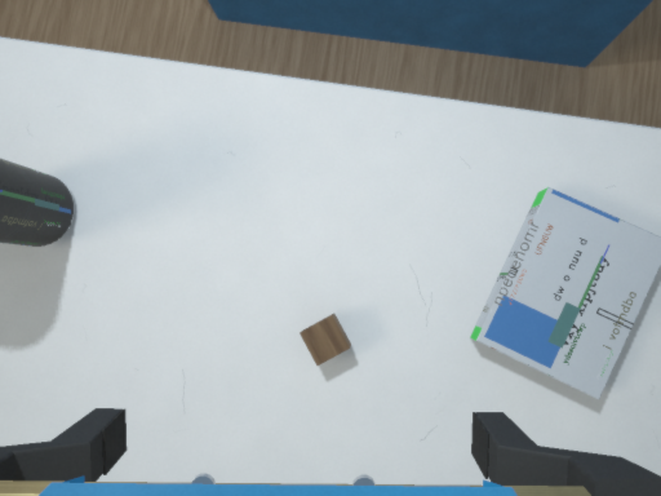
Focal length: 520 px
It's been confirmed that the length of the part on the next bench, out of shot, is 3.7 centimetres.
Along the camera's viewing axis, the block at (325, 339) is 33 centimetres out.
